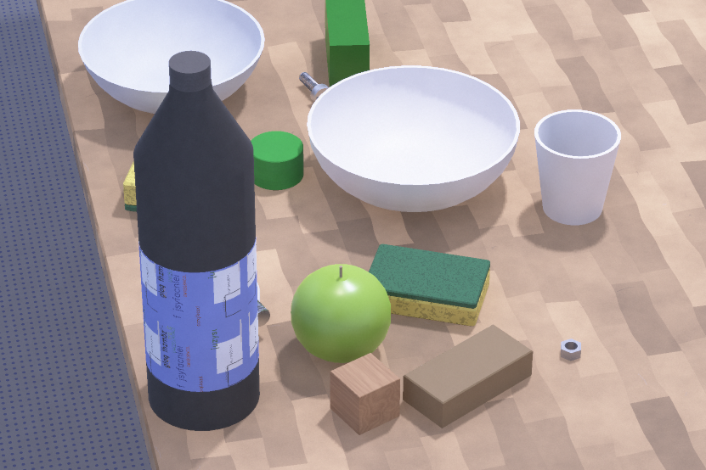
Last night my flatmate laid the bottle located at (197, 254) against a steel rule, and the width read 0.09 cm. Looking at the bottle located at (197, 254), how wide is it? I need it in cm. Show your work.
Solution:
0.09 cm can't be right, so I'll go by the picture.
Distance ≈ 180.7 cm
Opposite edges: (138, 242), (254, 239)
Apparent size = sqrt((254 - 138)^2 + (242 - 239)^2) = 116 px
Focal length ≈ 2440 px
Actual size = distance * apparent size / focal length = 180.7 * 116 / 2440 = 8.6 cm
